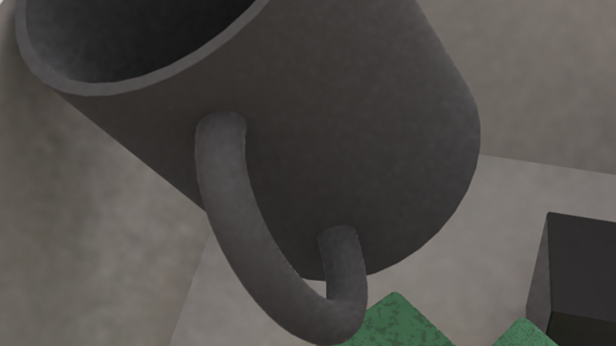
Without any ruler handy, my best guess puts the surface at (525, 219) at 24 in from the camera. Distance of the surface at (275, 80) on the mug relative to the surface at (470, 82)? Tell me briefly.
roughly 10.7 in
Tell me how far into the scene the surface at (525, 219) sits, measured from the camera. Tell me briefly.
About 17.5 in.
